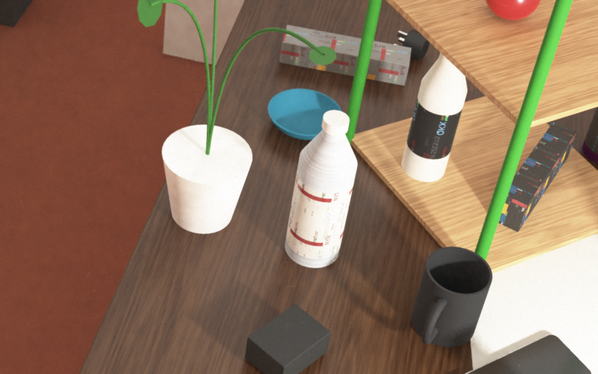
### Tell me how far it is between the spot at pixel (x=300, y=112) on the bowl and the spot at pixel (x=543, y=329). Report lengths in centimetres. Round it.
47 centimeters.

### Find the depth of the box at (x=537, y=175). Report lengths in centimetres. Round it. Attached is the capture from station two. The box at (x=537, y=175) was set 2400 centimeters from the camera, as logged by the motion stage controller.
I think there's been a mix-up: it looks like 152 centimeters, not 2400 centimeters.

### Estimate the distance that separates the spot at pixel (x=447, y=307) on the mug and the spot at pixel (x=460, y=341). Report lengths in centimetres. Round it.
6 centimeters.

